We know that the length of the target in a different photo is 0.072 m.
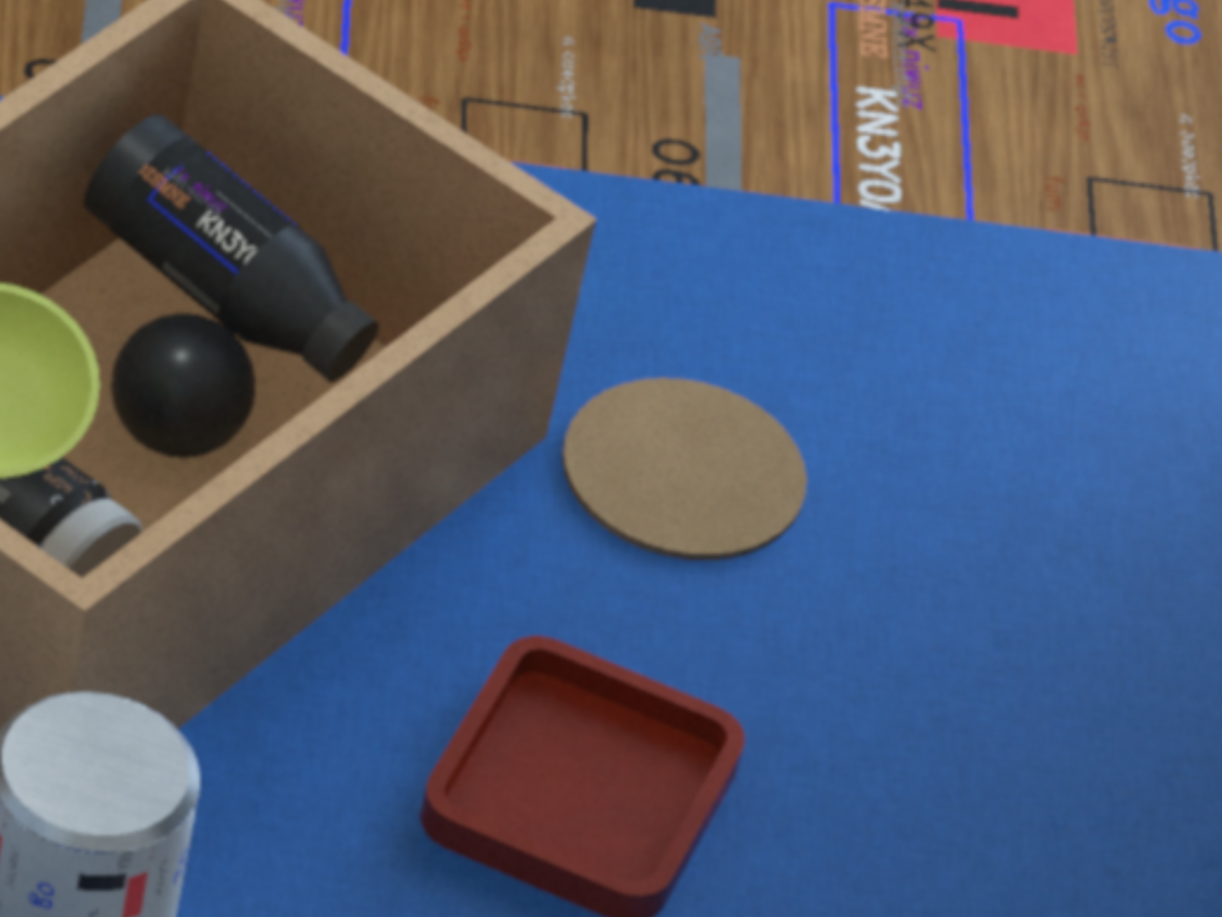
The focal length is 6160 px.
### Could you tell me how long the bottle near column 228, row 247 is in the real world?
0.13 m

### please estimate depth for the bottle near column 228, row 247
2.39 m

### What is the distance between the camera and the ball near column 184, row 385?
2.38 m

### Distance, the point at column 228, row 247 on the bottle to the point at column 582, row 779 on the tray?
0.25 m

